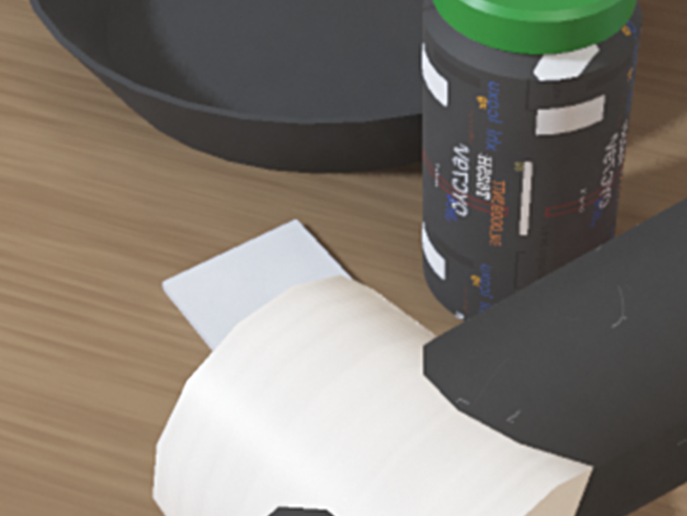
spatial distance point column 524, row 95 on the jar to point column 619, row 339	19.6 centimeters.
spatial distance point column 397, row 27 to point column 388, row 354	38.4 centimeters.
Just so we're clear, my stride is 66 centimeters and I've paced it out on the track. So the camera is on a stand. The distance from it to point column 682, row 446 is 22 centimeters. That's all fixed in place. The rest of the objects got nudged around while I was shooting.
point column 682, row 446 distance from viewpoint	22 centimeters.
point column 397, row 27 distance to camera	60.4 centimeters.
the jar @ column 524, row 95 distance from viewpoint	40.8 centimeters.
